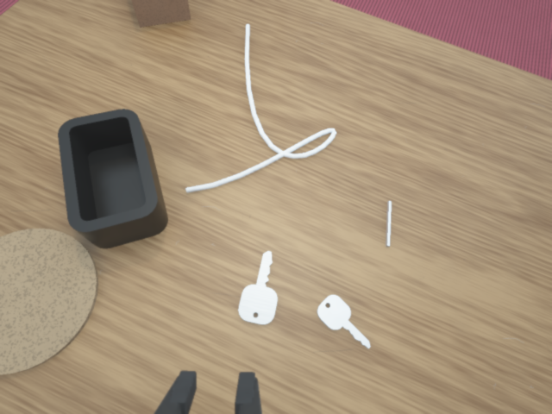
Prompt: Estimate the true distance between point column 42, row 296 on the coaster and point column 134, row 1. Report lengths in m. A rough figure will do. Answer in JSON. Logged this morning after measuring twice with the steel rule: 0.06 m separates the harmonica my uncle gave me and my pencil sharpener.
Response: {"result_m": 0.28}

